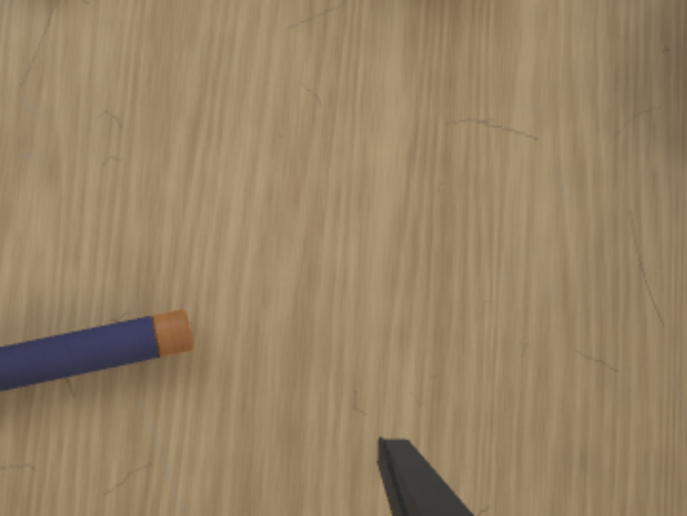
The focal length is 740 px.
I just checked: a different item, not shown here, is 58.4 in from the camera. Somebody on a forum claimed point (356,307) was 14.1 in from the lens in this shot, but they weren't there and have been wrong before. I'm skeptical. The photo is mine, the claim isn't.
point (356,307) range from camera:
10.2 in
